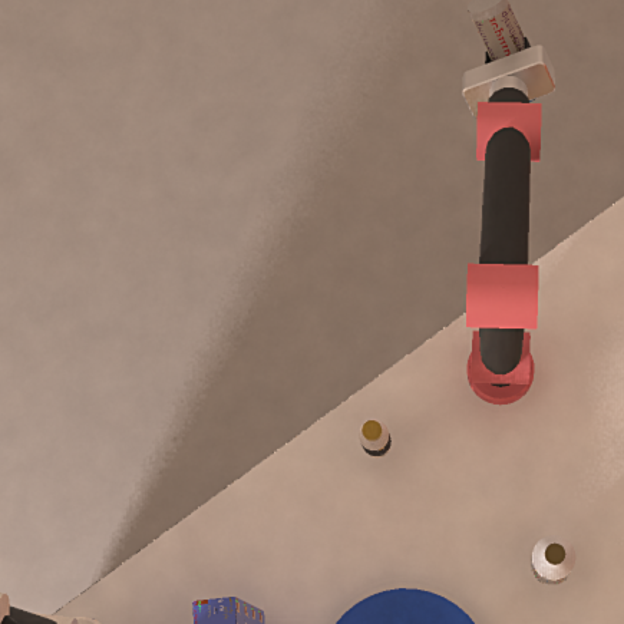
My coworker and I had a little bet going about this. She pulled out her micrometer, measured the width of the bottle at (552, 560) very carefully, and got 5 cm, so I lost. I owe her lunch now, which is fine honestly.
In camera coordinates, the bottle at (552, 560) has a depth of 180 cm.
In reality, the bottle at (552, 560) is 5 cm wide.
